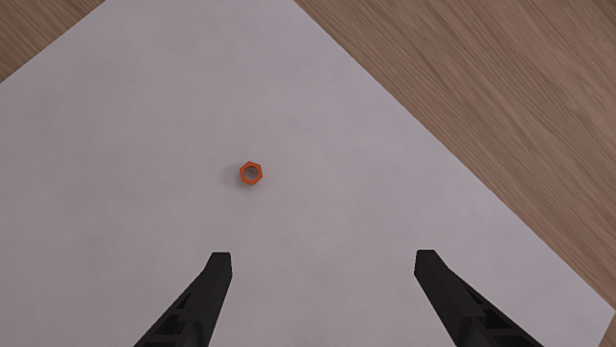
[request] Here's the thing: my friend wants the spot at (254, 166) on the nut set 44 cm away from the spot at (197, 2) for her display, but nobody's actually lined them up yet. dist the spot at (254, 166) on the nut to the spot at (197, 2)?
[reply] roughly 14 cm
